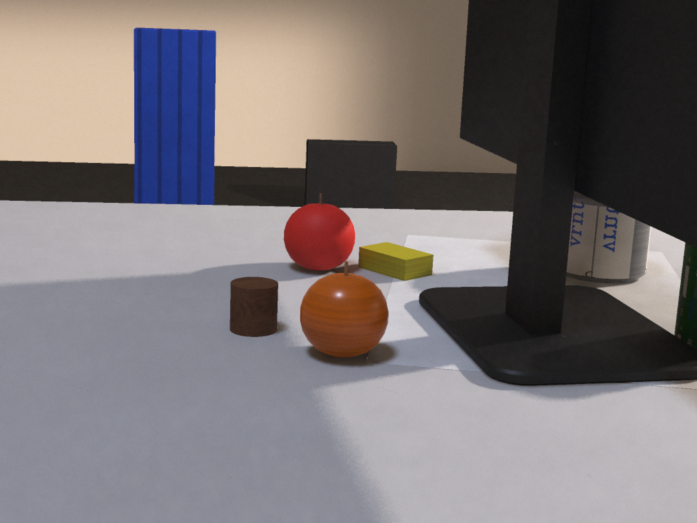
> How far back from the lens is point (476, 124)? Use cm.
103.5
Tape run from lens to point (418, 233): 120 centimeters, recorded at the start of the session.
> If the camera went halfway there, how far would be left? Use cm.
60
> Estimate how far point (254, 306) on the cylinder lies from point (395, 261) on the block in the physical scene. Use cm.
21.9
